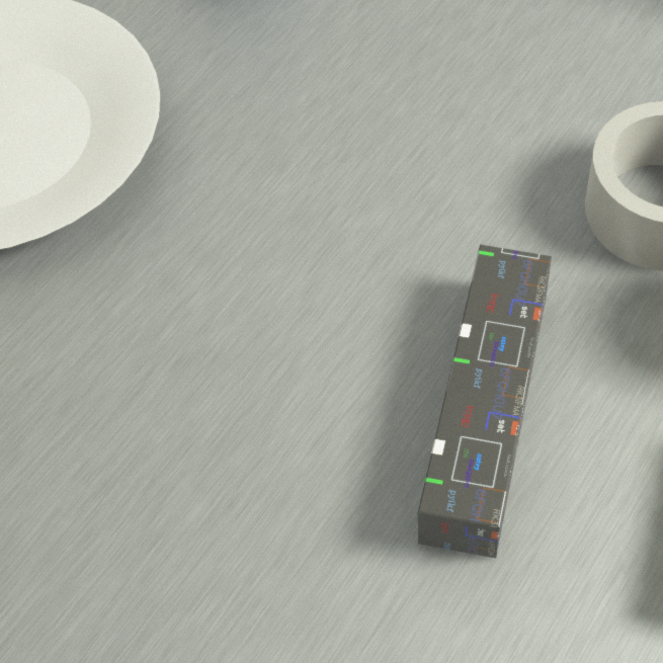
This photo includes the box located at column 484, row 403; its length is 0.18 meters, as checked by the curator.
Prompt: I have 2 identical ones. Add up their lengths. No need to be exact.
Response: 0.36 meters

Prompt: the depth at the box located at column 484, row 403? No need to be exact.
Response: about 0.68 meters

